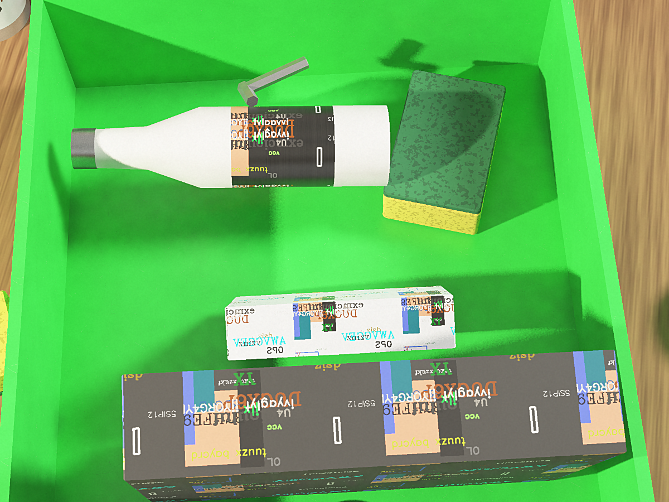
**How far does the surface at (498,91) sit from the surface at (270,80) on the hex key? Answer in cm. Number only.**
18.2

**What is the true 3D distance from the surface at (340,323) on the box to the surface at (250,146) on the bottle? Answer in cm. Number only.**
15.2

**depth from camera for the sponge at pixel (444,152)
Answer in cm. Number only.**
96.4

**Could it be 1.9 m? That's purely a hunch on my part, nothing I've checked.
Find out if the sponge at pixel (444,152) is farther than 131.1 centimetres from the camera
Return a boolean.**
False

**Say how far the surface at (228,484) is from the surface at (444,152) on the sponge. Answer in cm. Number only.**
33.2

